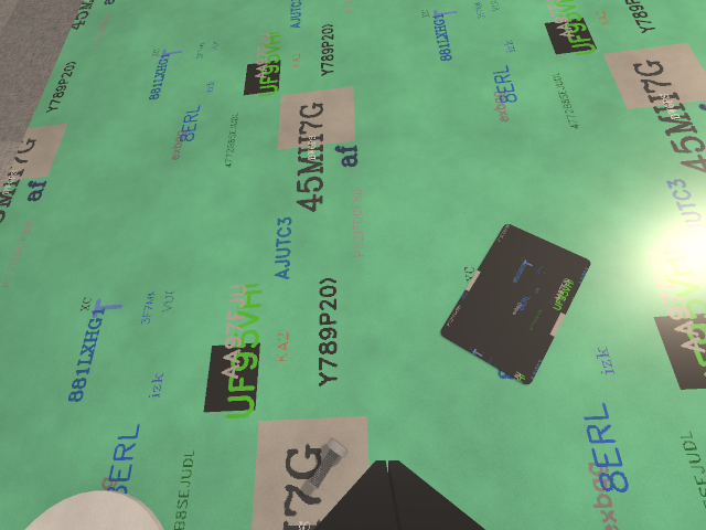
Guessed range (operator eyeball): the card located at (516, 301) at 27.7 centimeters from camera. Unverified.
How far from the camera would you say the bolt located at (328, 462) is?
20.5 centimeters
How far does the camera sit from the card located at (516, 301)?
23.5 centimeters
